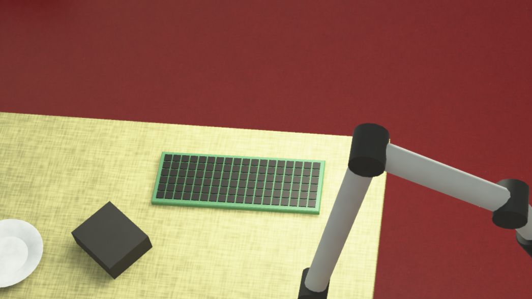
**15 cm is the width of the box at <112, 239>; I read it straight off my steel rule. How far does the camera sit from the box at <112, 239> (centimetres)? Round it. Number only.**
233

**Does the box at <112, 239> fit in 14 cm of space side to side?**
no

